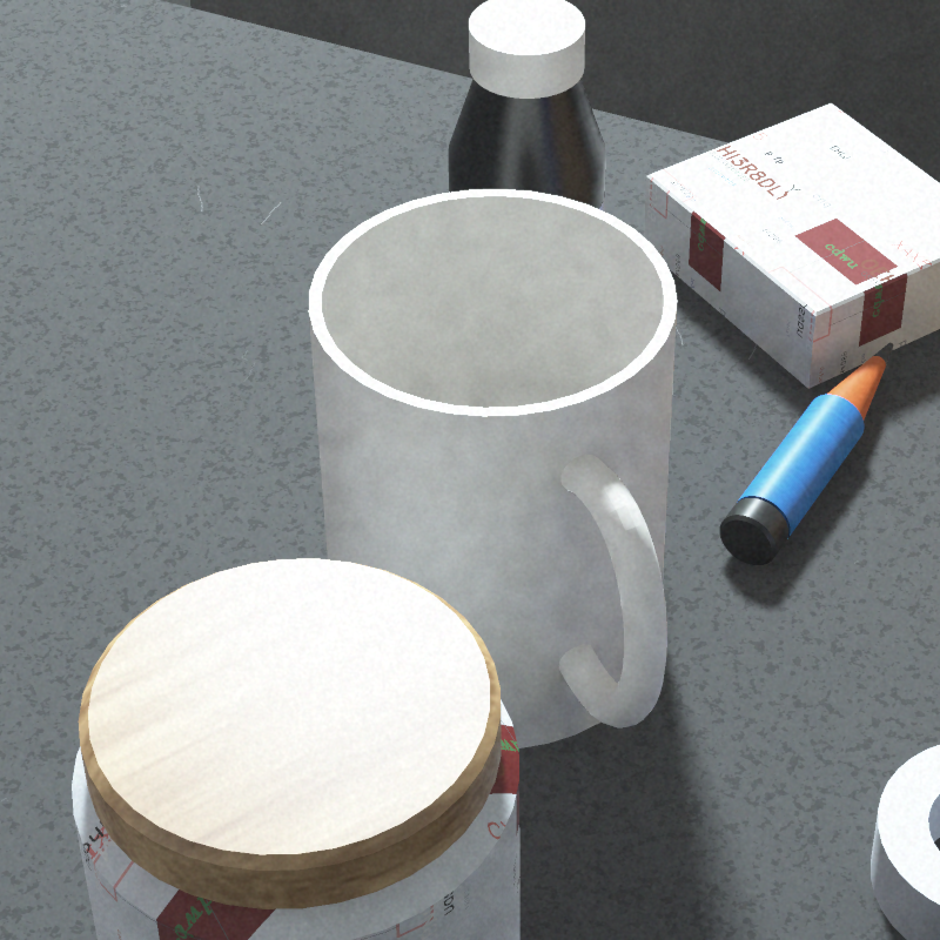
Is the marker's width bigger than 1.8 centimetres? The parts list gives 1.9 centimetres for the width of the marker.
Yep
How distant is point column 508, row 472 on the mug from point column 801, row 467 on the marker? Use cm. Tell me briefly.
Straight line: 16.2 centimetres.
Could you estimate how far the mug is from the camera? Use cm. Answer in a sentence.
That's 63.5 centimetres.
